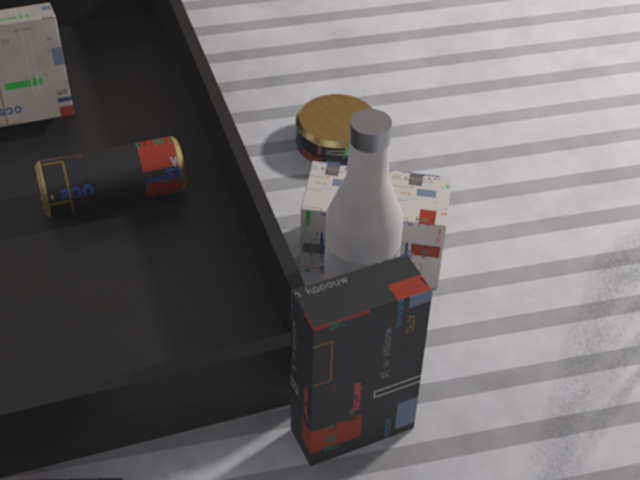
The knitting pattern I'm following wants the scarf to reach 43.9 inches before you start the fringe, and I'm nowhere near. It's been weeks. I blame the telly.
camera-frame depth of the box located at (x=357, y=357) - 30.6 inches.
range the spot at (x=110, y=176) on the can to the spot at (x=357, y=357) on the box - 13.9 inches.
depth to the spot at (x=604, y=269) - 39.7 inches.
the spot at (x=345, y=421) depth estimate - 32.6 inches.
